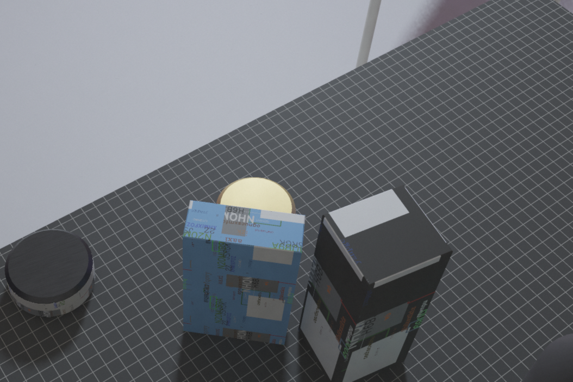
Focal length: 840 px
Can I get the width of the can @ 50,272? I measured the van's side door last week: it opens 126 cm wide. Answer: It measures about 8 cm.
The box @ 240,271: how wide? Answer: 10 cm wide.
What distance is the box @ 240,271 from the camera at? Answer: 72 cm or so.
